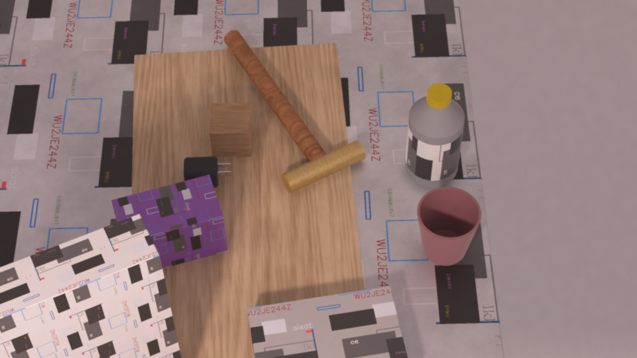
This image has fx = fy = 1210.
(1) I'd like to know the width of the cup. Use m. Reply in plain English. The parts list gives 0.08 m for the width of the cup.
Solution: 0.08 m
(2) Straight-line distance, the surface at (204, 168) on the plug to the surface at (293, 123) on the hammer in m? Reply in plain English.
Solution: Straight line: 0.15 m.
